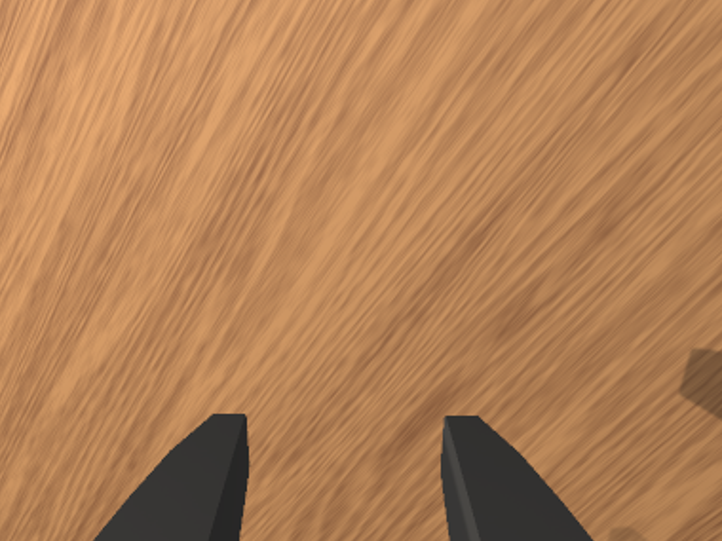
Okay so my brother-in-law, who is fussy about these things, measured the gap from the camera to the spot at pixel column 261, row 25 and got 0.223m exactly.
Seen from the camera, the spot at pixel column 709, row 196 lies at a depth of 0.205m.
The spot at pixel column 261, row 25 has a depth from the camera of 0.223m.
